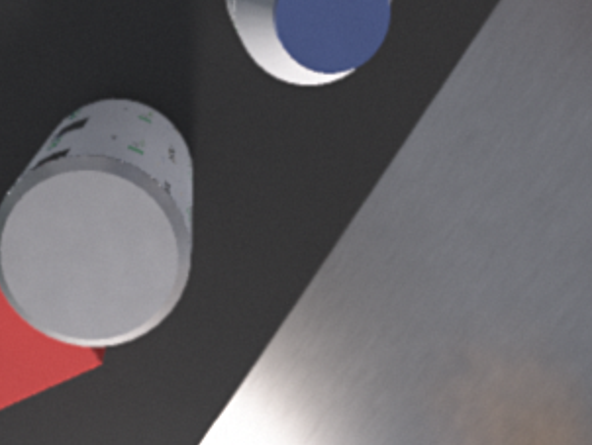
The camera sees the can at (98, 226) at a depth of 29.7 cm.
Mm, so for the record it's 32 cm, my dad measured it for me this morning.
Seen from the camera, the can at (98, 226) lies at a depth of 32 cm.
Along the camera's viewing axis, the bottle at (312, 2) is 27.7 cm out.
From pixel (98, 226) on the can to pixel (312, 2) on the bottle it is 10.5 cm.
